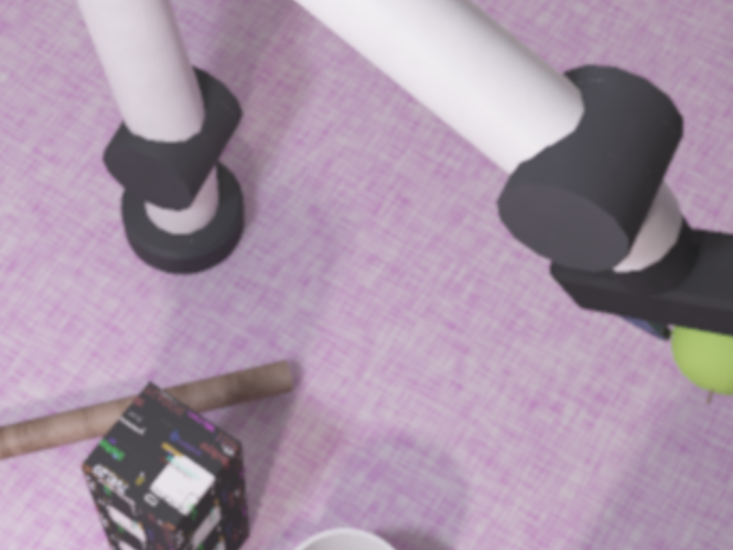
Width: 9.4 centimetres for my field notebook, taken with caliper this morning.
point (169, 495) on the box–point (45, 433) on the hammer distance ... 22 centimetres
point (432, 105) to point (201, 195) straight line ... 38 centimetres
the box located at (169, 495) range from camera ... 95 centimetres
